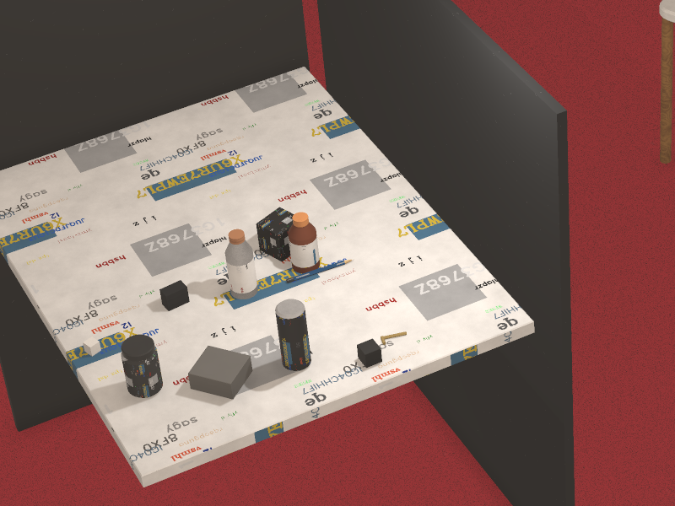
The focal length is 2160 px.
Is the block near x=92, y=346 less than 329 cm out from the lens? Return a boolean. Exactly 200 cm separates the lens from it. True
